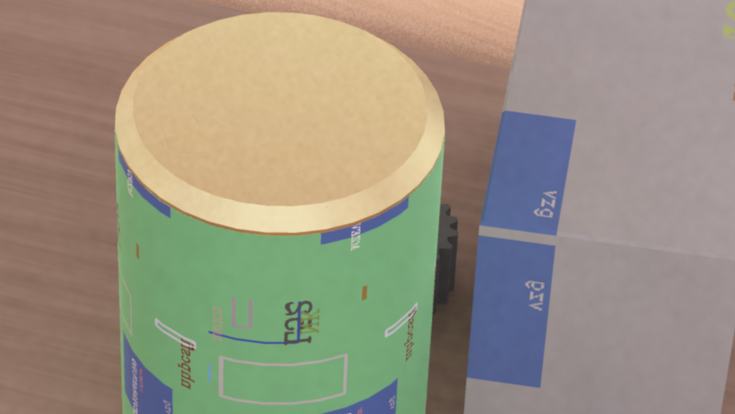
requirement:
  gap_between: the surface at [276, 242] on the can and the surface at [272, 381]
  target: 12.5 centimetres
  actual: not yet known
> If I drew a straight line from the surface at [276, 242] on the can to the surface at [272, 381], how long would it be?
4.3 centimetres
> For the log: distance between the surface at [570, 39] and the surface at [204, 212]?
13.9 centimetres
